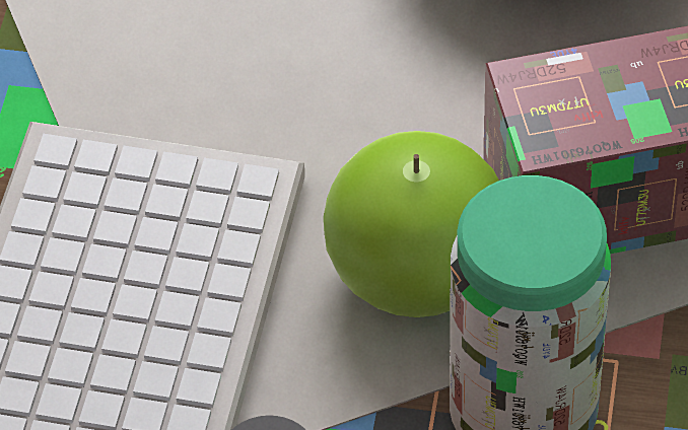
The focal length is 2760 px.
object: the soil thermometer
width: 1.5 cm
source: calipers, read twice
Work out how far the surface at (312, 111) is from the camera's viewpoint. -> 130 cm
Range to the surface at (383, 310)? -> 122.9 cm
